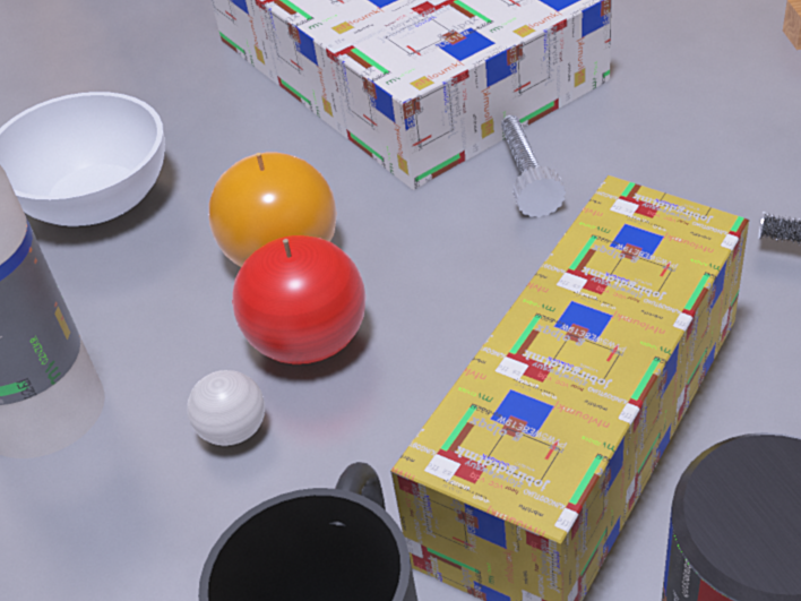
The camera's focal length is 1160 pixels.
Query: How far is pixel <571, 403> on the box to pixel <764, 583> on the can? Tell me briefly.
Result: approx 0.129 m
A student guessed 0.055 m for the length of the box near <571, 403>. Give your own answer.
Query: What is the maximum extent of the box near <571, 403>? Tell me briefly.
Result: Somewhere around 0.213 m.
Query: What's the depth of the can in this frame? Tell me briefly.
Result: Close to 0.385 m.
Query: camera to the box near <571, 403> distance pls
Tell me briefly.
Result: That's 0.484 m.
